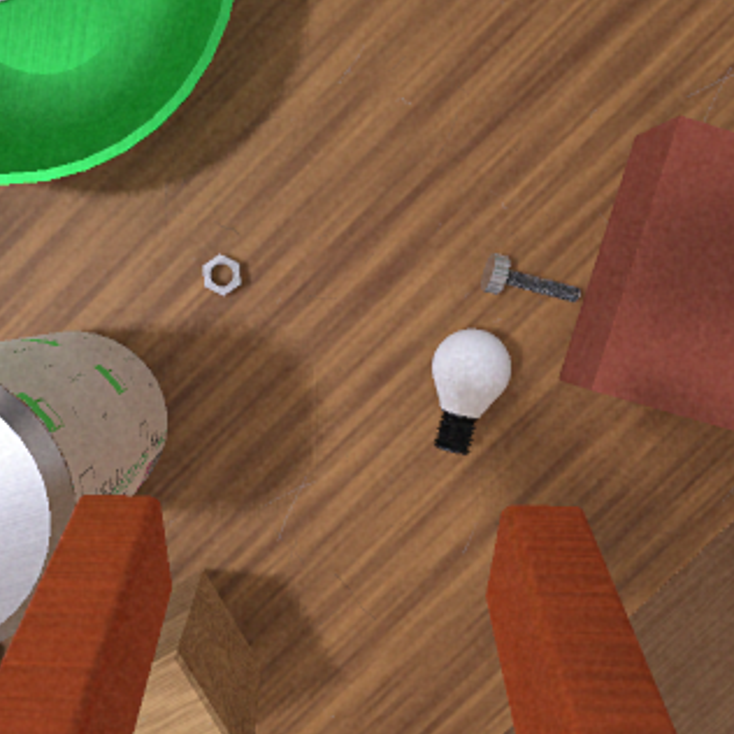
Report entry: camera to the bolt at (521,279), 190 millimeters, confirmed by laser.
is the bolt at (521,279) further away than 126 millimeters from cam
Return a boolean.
true
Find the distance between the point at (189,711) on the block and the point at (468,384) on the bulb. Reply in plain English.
98 millimeters
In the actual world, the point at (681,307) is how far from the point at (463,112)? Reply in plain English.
74 millimeters
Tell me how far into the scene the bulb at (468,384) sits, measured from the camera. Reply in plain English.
It's 179 millimeters away.
